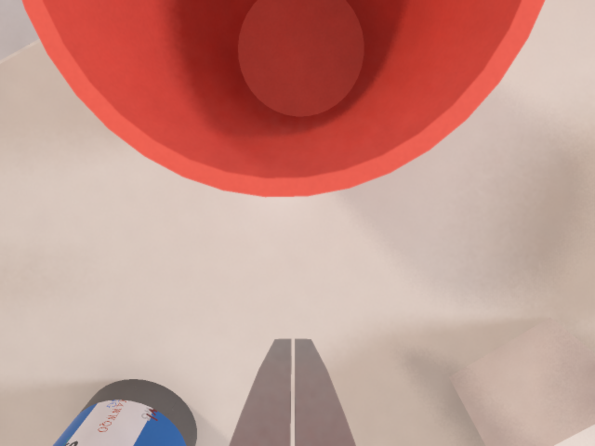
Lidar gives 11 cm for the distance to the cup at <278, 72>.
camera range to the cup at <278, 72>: 11 cm
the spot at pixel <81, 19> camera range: 4.7 cm
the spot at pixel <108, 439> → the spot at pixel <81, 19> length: 11.4 cm
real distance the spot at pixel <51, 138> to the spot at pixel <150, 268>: 5 cm
